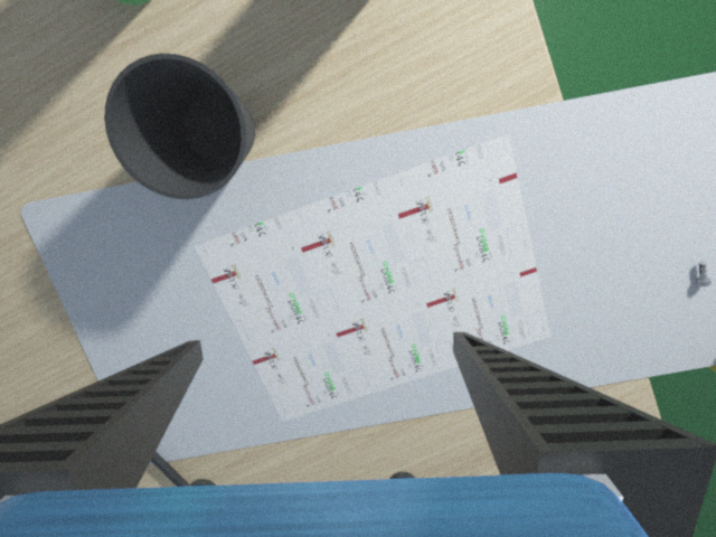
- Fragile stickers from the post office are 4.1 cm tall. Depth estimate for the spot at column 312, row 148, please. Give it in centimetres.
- Roughly 34.7 cm.
